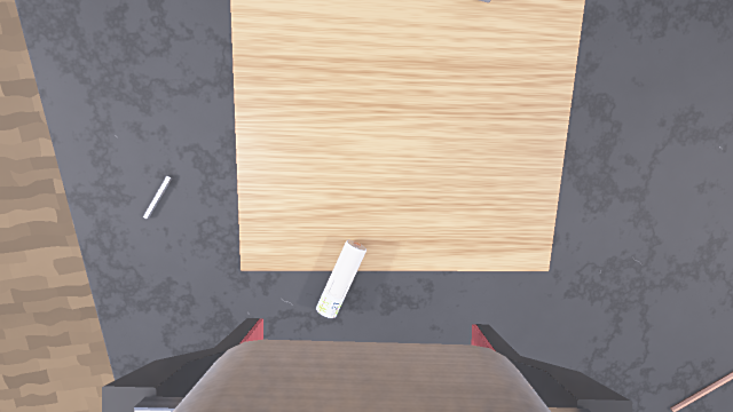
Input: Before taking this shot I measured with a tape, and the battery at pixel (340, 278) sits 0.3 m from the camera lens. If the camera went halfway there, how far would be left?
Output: 0.15 m
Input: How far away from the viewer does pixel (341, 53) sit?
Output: 0.281 m
